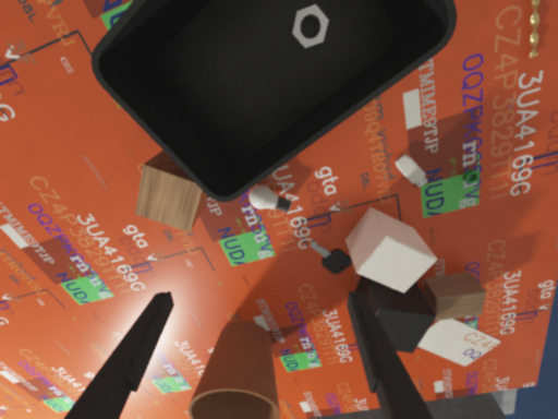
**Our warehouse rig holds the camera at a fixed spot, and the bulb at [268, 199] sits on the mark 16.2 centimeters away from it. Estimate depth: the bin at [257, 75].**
14 centimeters.

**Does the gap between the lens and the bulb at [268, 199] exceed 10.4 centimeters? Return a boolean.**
True

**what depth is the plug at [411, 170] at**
16 centimeters.

